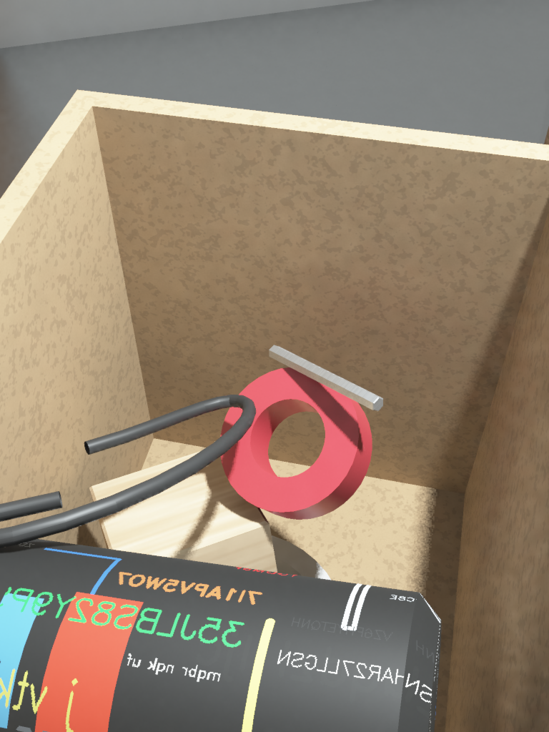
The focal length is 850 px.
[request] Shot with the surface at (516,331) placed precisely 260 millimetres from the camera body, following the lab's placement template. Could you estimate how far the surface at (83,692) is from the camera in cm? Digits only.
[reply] 14
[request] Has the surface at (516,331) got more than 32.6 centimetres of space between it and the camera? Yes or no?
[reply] no
